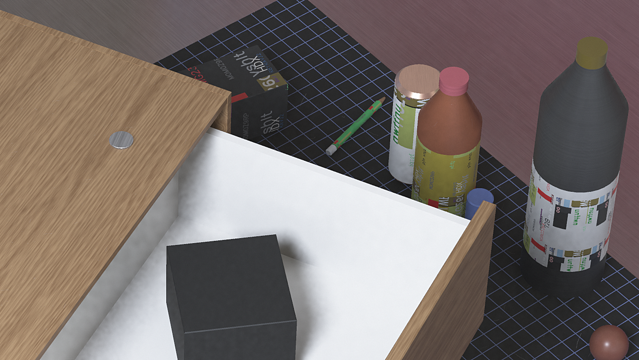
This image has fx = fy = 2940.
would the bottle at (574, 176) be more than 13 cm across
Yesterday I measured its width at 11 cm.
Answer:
No
